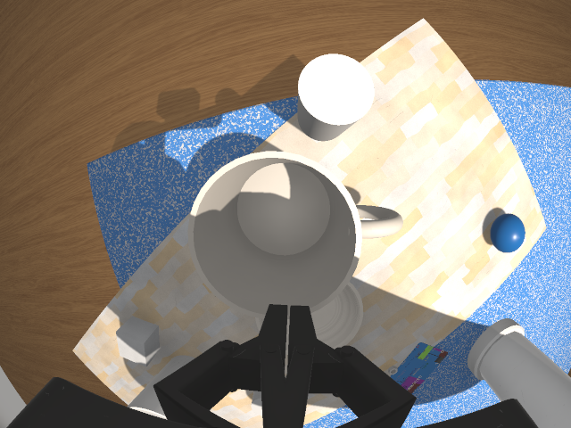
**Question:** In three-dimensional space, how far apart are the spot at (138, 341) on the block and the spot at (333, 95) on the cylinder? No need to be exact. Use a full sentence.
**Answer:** Measured in 3D, the distance from the spot at (138, 341) on the block to the spot at (333, 95) on the cylinder is 11 inches.

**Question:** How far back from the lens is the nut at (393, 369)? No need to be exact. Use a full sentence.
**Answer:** The scene depth at the nut at (393, 369) is 10 inches.

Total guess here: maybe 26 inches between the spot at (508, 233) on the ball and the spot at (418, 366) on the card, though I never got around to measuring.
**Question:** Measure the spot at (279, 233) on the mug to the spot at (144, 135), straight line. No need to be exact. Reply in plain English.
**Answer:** Straight-line distance, the spot at (279, 233) on the mug to the spot at (144, 135): 44 inches.

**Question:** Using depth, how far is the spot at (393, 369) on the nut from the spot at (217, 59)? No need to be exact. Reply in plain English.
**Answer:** Straight-line distance, the spot at (393, 369) on the nut to the spot at (217, 59): 48 inches.

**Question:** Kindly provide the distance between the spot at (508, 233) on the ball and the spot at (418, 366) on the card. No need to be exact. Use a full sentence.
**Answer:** Measured in 3D, the distance from the spot at (508, 233) on the ball to the spot at (418, 366) on the card is 7 inches.

